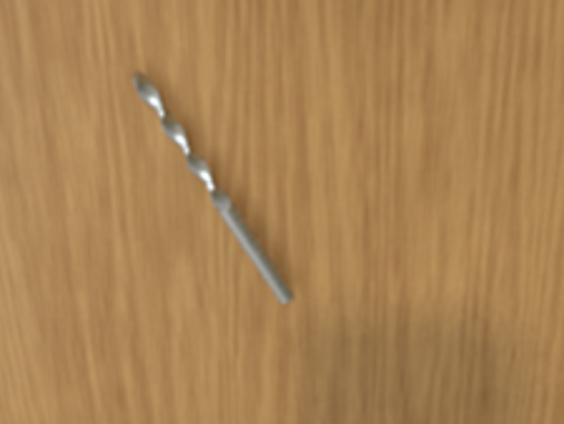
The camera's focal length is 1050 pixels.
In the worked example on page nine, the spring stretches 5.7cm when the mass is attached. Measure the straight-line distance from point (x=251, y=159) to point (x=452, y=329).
Roughly 5.7cm

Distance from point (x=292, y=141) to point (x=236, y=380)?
Roughly 5.6cm

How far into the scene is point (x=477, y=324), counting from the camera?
Roughly 21.4cm

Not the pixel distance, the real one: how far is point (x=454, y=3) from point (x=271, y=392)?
Roughly 8.9cm

